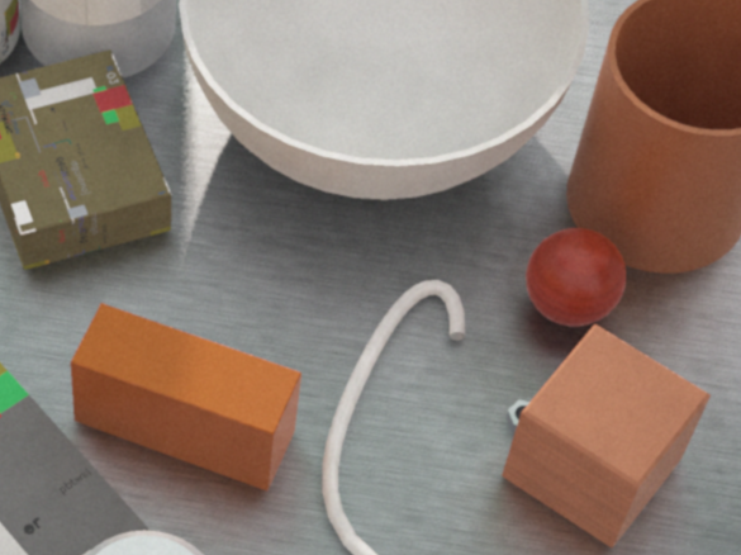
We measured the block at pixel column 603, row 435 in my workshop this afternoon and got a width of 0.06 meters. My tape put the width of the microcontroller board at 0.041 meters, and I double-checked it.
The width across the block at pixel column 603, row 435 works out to 0.06 meters.
